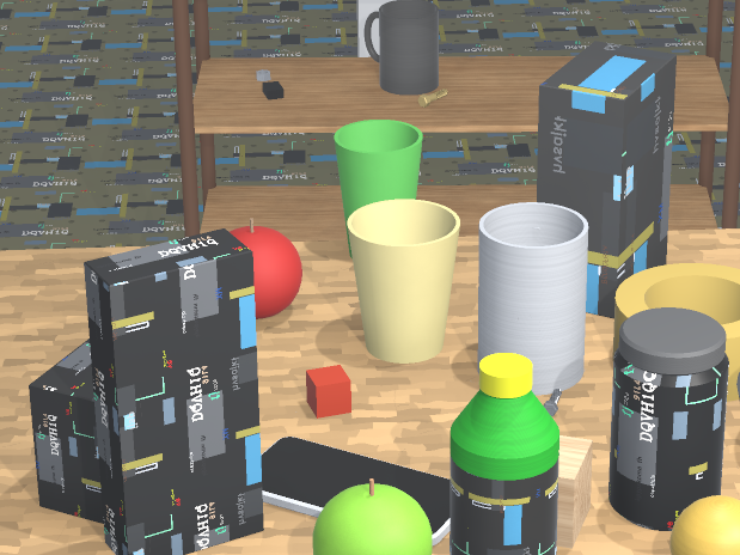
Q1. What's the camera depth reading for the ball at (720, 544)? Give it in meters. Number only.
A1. 1.29

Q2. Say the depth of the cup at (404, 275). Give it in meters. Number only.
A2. 1.54

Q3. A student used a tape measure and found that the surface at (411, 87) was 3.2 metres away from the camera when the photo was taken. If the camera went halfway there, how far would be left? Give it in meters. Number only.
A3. 1.6

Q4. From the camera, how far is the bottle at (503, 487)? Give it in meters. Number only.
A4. 1.28

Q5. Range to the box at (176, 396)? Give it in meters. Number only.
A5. 1.32

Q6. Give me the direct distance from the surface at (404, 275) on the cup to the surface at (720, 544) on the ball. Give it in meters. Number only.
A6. 0.34

